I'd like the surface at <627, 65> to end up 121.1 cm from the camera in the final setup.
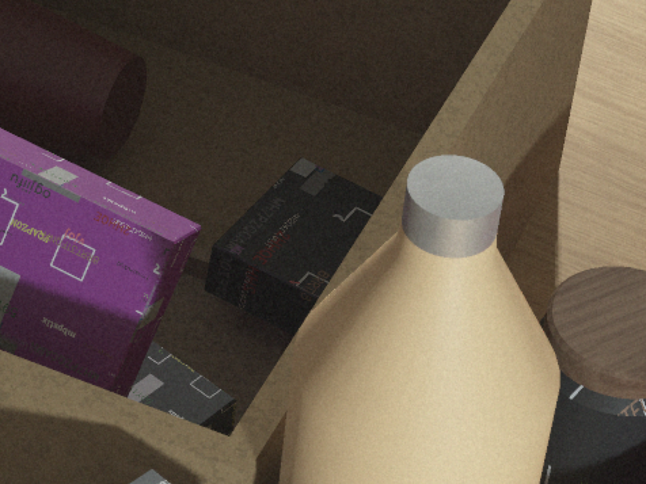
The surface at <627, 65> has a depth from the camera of 134.5 cm.
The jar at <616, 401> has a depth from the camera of 103.6 cm.
